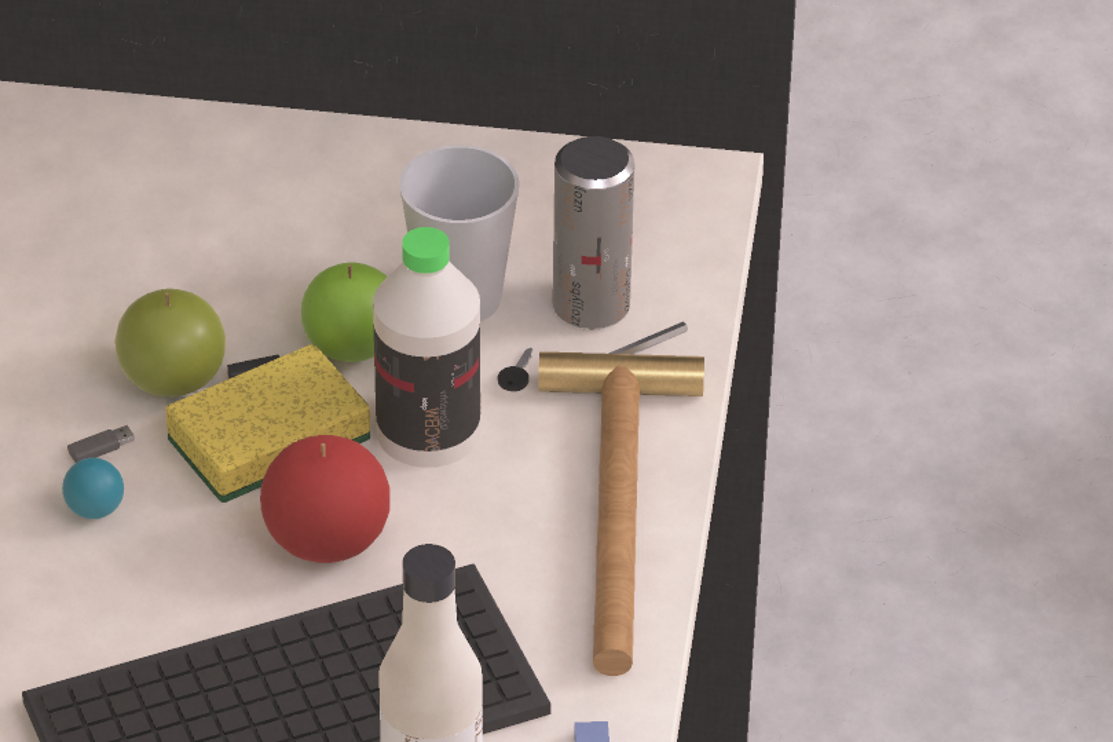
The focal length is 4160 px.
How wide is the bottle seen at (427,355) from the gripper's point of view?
Looks like 0.07 metres.

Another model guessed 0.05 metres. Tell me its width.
About 0.07 metres across.

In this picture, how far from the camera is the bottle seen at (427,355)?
2.67 metres, roughly.

